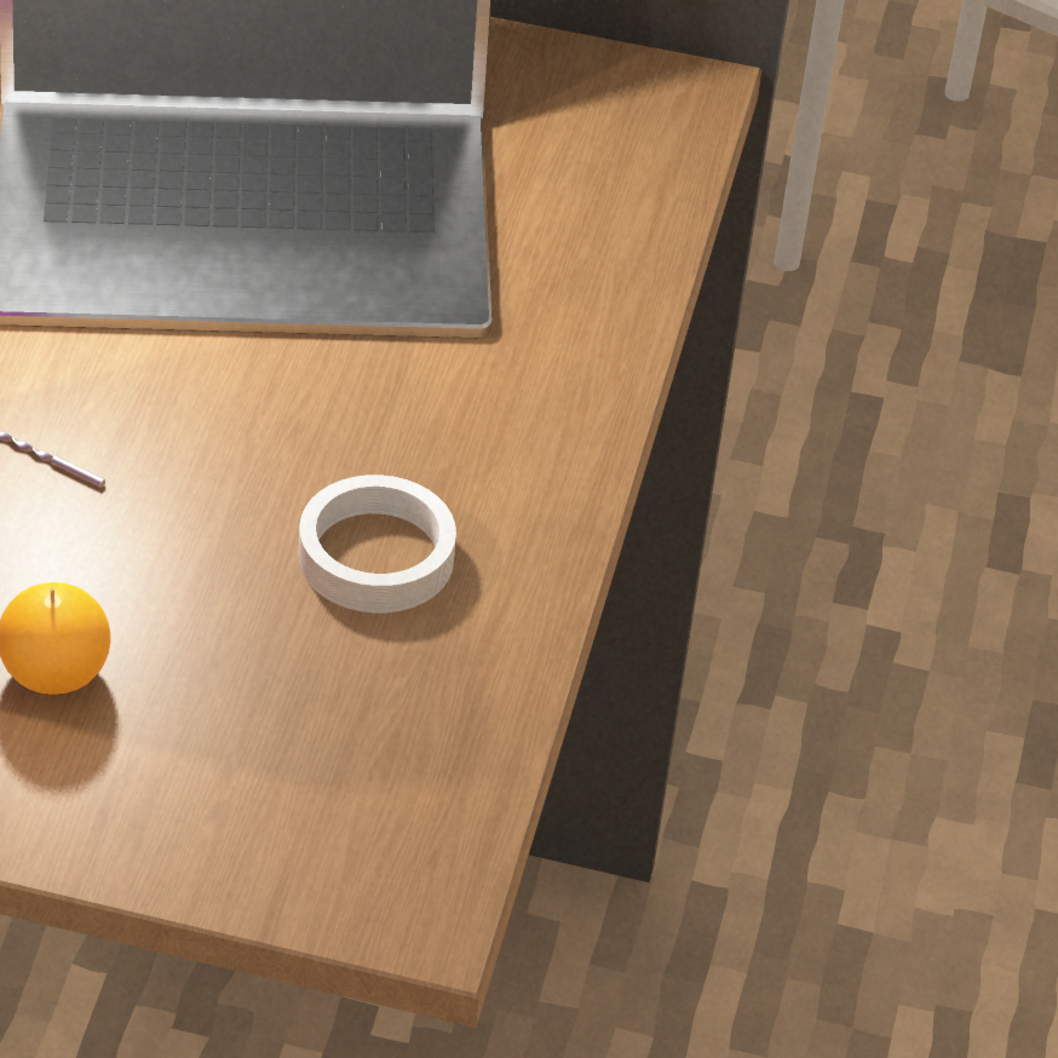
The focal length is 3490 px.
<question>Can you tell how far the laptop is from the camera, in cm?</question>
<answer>240 centimetres</answer>
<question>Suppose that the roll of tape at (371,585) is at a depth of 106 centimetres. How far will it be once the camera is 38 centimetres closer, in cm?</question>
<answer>68 centimetres</answer>
